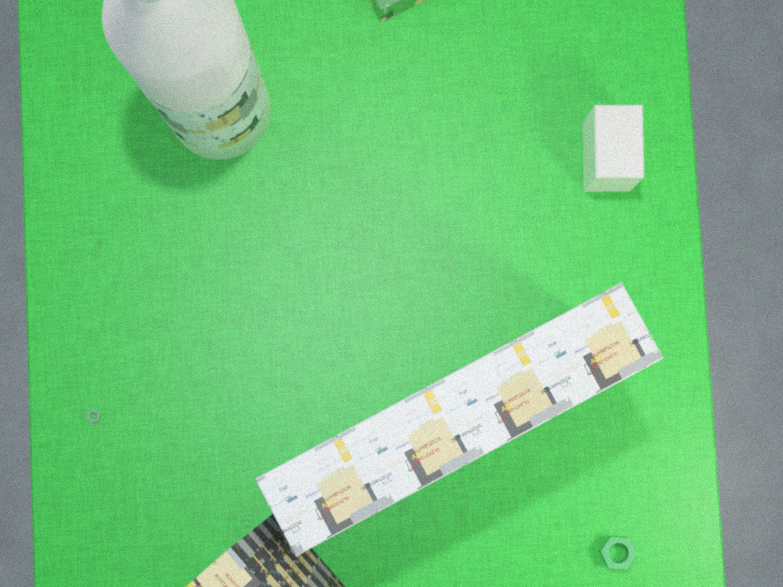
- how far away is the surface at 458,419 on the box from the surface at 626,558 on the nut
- 10.5 inches
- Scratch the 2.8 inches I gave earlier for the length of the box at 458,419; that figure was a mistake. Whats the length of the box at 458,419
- 11 inches
